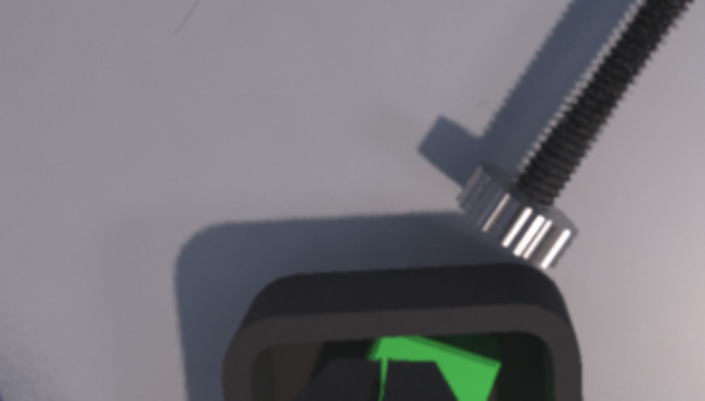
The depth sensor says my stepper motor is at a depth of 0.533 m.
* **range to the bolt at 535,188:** 0.235 m
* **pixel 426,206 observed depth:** 0.257 m
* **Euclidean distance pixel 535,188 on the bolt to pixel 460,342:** 0.043 m
